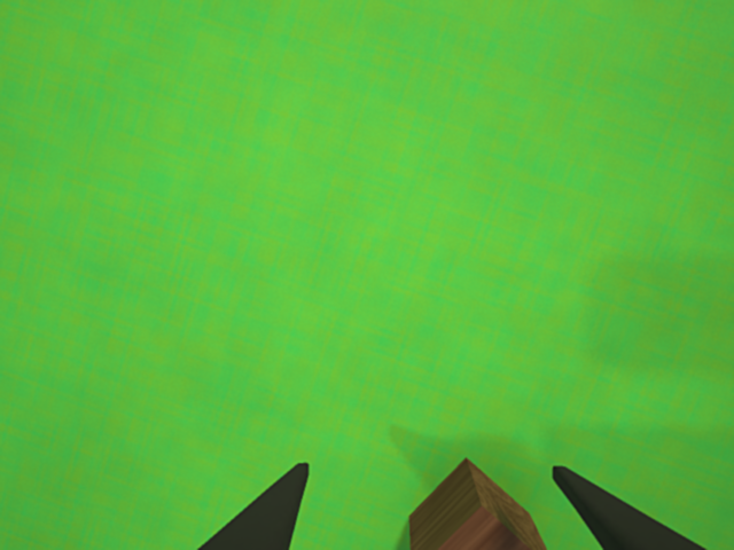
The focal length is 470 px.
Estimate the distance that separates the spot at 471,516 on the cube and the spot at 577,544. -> 6.2cm.
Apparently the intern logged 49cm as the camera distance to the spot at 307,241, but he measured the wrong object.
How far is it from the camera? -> 17.1cm.
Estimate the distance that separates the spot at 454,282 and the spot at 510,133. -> 5.6cm.
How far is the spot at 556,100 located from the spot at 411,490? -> 15.1cm.
